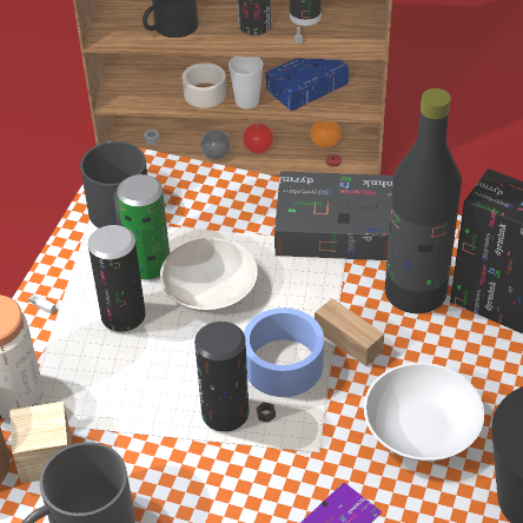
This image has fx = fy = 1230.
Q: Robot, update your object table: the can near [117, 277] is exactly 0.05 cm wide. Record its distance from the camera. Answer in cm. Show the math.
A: 0.05 cm can't be right, so I'll go by the picture.
True span ≈ 5.2 cm
Edges: (94, 281), (140, 275)
Span in pixels = sqrt((140 - 94)^2 + (281 - 275)^2) = 46 px
Depth = focal length * true span / span in pixels = 1230 * 5.2 / 46 = 139.0 cm
